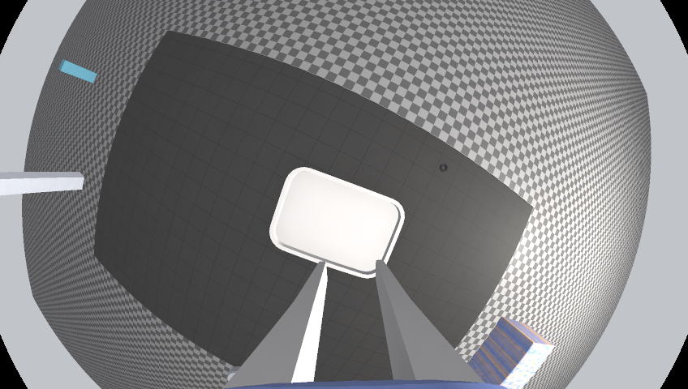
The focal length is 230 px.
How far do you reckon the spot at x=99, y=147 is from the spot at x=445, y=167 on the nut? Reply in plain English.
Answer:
I'd say 2.152 meters.
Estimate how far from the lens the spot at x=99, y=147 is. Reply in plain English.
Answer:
I'd estimate 1.016 meters.
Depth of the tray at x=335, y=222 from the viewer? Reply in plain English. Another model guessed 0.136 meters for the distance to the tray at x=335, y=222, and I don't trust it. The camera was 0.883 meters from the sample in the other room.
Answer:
The camera is 0.368 meters from the tray at x=335, y=222.
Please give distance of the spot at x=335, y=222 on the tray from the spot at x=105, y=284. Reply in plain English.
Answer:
About 2.218 meters, straight-line.
